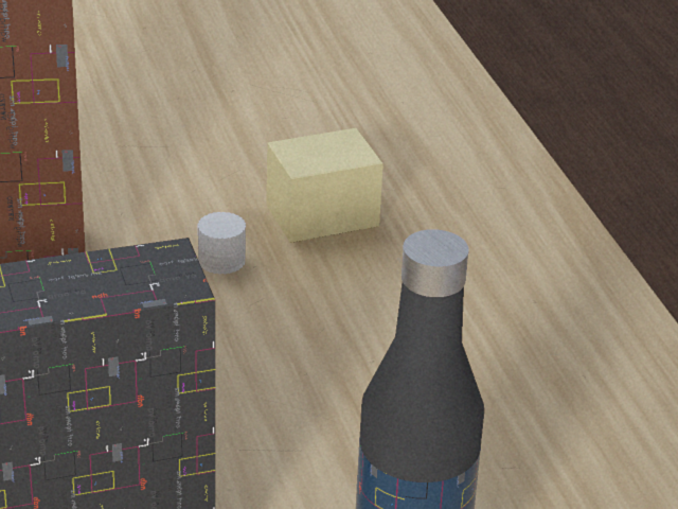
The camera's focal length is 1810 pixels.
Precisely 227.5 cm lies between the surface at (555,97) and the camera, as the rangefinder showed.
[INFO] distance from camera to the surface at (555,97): 227.5 cm
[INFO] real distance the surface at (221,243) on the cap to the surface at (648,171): 124.3 cm
